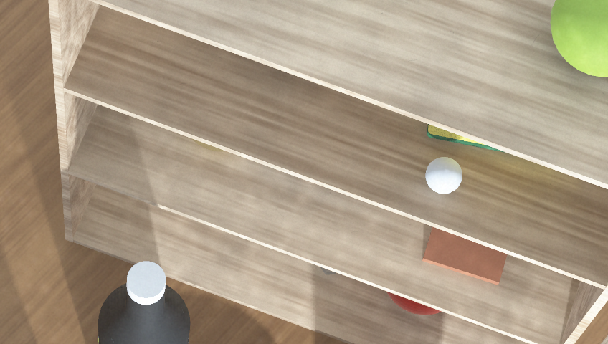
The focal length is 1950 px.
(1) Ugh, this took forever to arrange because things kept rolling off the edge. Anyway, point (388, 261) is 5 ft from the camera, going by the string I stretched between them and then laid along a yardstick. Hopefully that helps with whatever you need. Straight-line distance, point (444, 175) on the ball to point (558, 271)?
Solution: 0.3 ft
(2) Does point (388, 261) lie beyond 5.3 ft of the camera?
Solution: No
